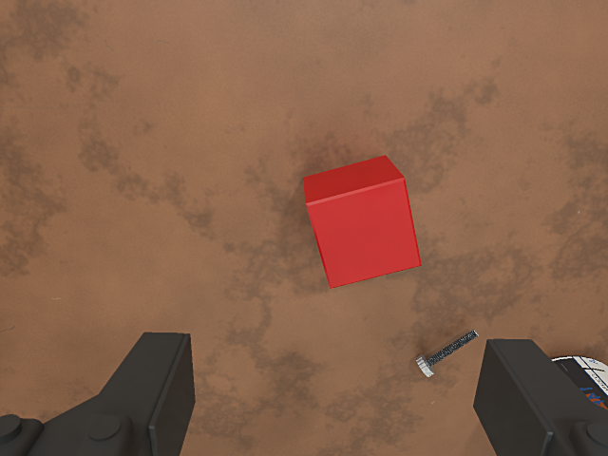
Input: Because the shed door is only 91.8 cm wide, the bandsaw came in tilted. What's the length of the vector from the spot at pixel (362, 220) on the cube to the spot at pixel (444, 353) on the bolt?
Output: 11 cm
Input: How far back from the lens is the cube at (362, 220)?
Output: 18 cm
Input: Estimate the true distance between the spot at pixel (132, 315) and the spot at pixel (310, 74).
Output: 15.3 cm
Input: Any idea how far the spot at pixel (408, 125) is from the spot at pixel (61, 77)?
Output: 15.3 cm
